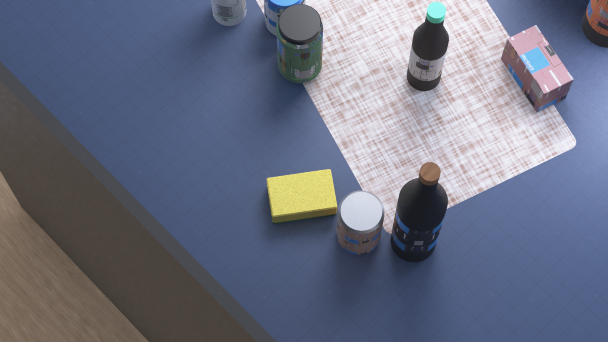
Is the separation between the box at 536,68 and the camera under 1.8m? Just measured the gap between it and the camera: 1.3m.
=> Yes.
